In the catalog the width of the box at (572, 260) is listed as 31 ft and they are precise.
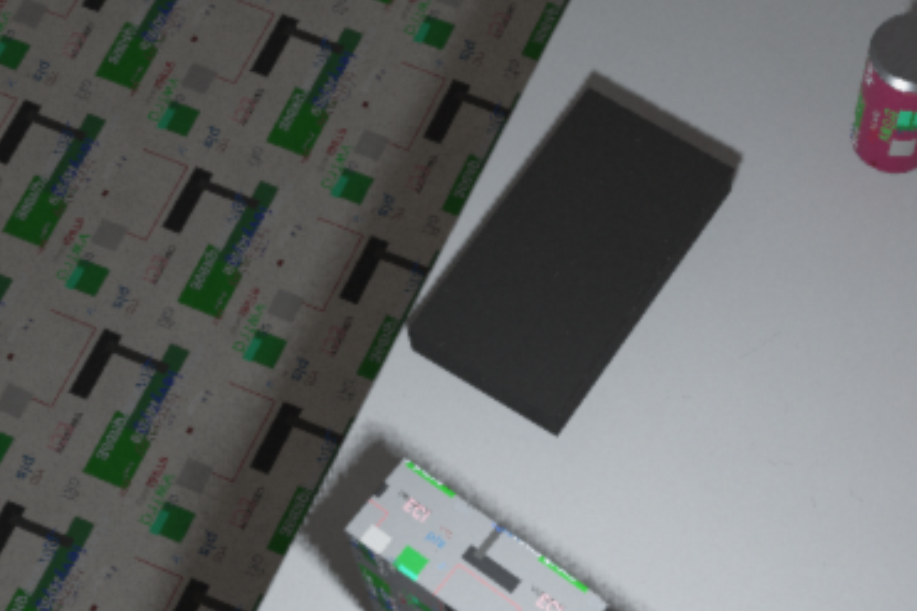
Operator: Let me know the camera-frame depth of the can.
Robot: 4.6 ft
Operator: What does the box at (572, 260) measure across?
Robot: Roughly 0.4 ft. The 31 ft figure must have the wrong number or unit.
